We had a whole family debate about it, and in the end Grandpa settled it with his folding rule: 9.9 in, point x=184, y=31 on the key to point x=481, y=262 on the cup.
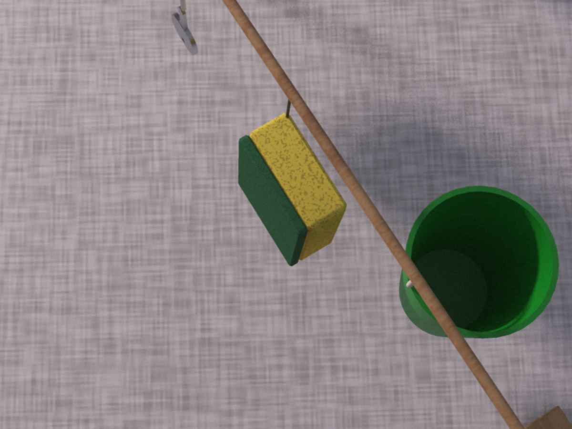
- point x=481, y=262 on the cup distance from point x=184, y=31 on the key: 9.9 in
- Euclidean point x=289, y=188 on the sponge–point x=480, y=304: 6.2 in
